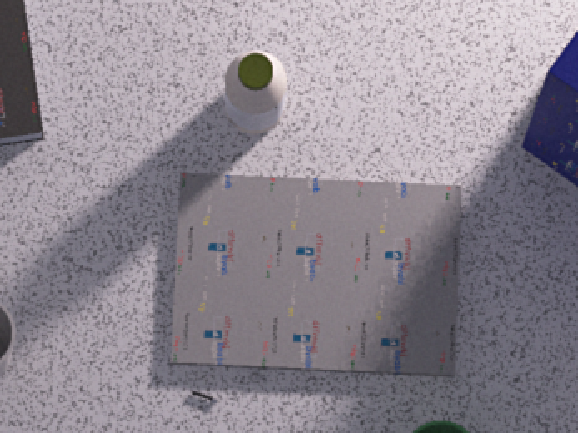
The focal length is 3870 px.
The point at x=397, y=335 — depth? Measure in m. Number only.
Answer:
3.36
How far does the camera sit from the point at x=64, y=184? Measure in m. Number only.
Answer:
3.4
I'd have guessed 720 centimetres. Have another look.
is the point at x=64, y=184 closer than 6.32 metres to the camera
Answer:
yes
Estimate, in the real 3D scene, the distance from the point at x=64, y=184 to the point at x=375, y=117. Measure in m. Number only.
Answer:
0.28
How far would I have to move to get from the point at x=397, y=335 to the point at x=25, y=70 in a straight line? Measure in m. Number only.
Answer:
0.4
